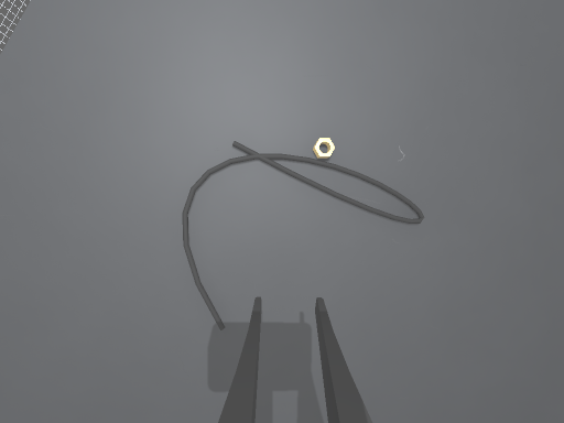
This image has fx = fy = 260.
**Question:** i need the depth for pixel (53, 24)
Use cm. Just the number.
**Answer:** 16.6

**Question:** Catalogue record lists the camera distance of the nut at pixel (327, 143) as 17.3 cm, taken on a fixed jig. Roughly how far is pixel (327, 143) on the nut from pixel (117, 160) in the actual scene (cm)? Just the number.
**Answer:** 13.4

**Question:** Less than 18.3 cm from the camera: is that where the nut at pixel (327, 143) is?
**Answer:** yes

